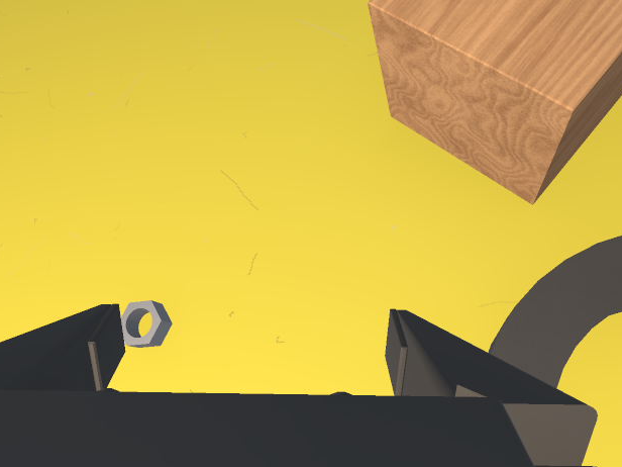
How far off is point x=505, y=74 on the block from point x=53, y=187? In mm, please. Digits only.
196
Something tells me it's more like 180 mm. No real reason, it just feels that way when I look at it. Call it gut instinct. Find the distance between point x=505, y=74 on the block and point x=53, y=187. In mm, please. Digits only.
196
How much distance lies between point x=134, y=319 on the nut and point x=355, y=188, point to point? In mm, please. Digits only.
98
